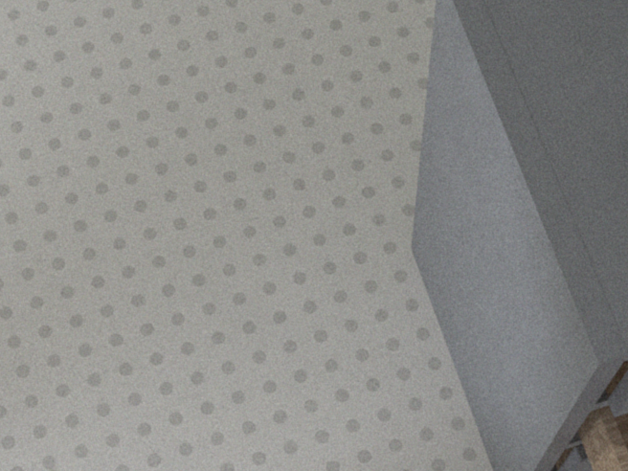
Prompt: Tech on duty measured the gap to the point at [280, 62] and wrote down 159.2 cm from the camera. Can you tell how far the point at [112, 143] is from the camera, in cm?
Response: about 156.4 cm

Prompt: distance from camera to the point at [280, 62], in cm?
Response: 159.2 cm

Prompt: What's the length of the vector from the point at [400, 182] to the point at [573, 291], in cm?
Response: about 65.3 cm

